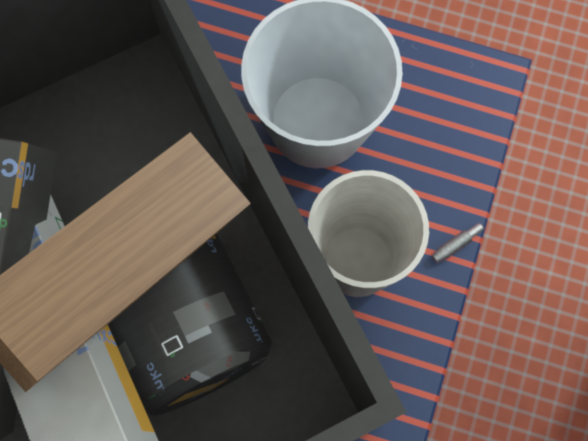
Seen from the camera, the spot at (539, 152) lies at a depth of 133cm.
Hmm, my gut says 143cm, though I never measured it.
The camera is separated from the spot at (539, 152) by 133cm.
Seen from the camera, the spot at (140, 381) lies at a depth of 49cm.
